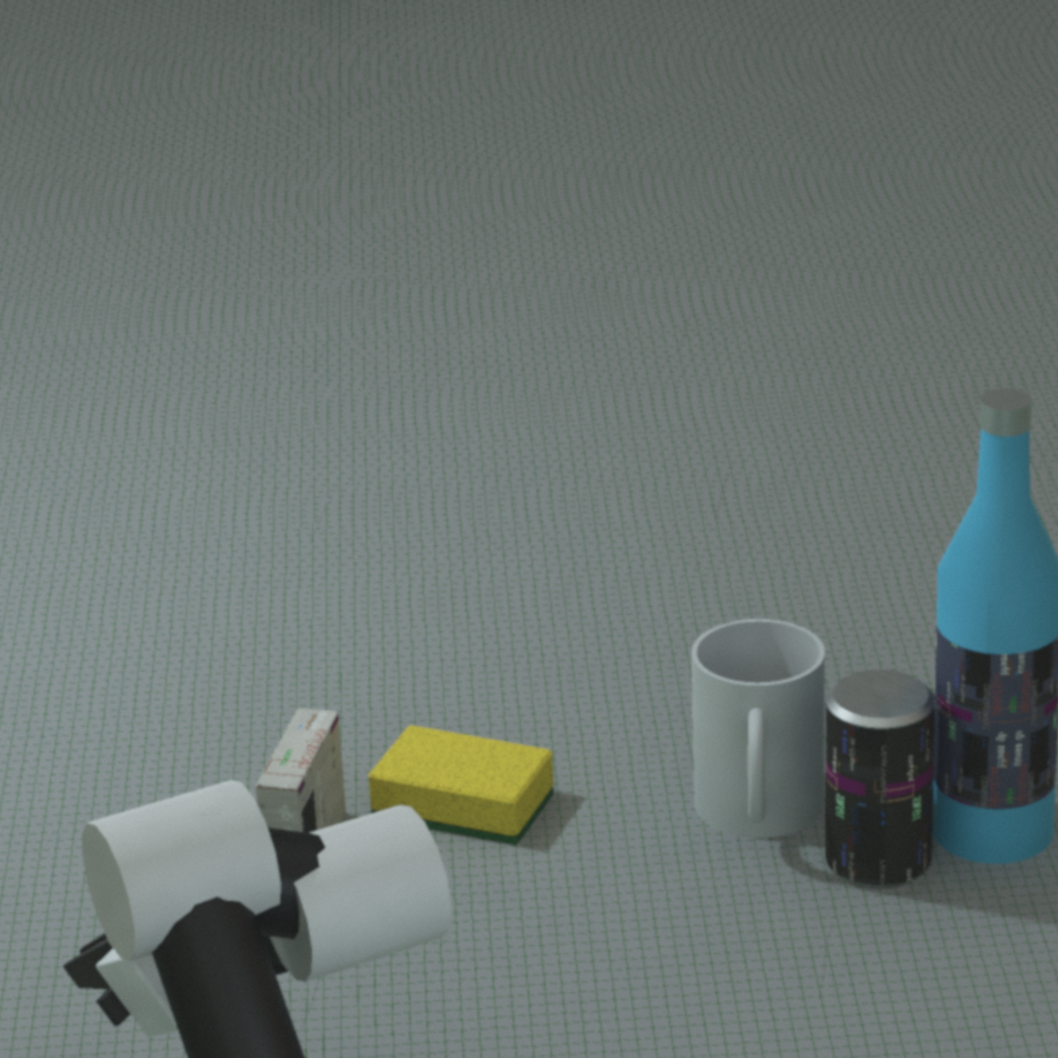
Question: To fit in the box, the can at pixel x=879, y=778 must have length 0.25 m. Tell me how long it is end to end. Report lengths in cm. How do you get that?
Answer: Distance: about 202.0 cm
Endpoints: (880, 669), (880, 887)
Apparent size = 887 - 669 = 218 px
Focal length: about 3310 px
Real size = distance * apparent size / focal length = 202.0 * 218 / 3310 = 13.3 cm
